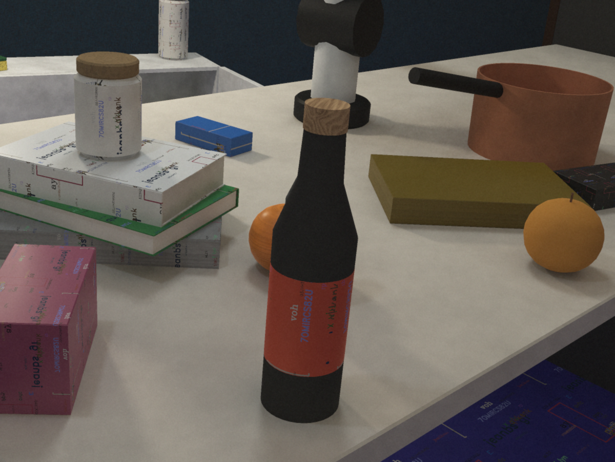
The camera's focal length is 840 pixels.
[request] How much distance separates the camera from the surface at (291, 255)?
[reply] 56.2 cm
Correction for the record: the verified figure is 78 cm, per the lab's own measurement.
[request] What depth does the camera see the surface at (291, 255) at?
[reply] 78 cm
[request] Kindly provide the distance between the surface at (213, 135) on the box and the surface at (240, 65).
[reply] 403.9 cm
